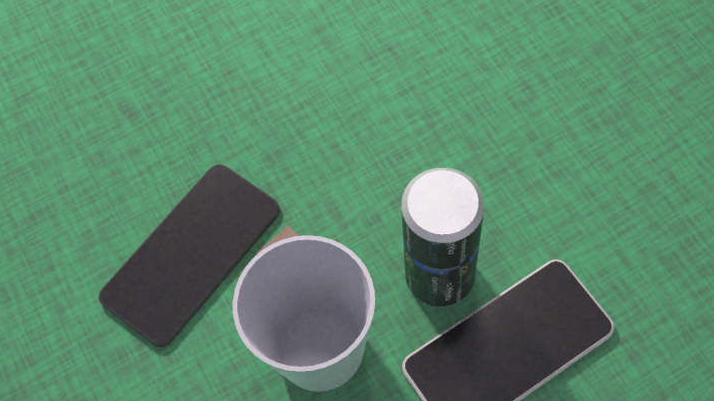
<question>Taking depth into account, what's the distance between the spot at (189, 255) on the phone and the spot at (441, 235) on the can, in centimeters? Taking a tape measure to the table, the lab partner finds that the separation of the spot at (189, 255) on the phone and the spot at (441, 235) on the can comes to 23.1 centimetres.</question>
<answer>23.1 centimetres</answer>
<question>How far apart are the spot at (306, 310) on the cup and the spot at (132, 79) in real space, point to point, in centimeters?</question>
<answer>26.1 centimetres</answer>
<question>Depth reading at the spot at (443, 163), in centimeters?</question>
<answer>77.3 centimetres</answer>
